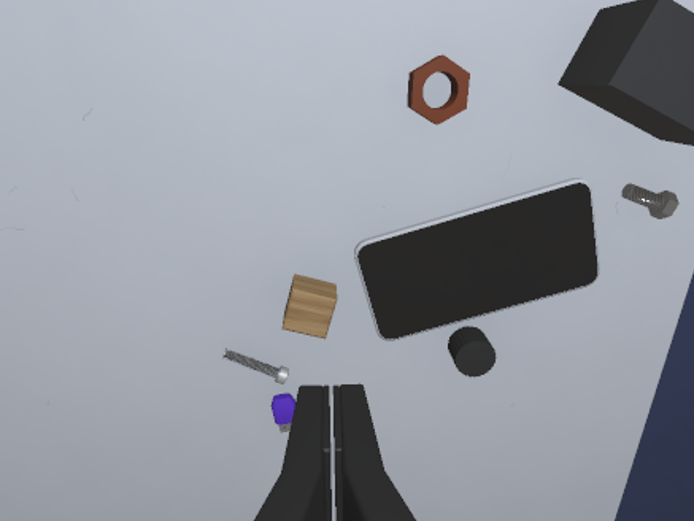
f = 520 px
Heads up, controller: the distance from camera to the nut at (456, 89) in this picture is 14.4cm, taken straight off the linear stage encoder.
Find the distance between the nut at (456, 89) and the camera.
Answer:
14.4cm
